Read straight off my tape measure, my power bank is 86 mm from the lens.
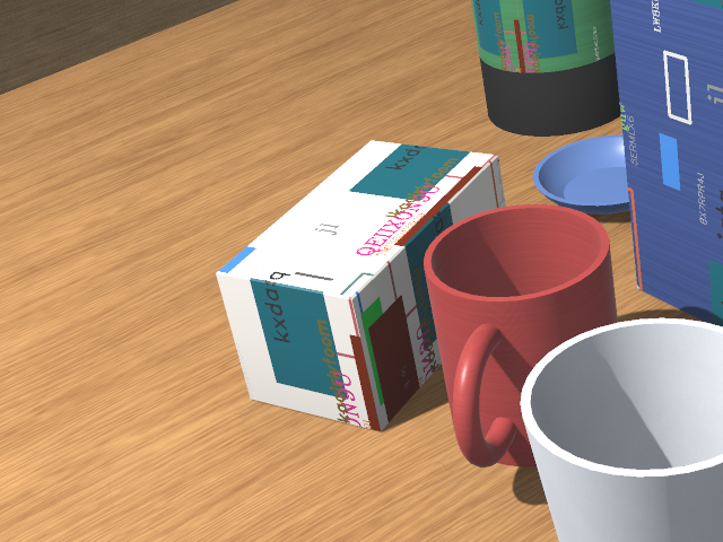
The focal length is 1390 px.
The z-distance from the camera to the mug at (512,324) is 519 mm.
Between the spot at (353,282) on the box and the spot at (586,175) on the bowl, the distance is 224 mm.
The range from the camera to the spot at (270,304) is 585 mm.
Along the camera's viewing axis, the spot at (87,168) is 879 mm out.
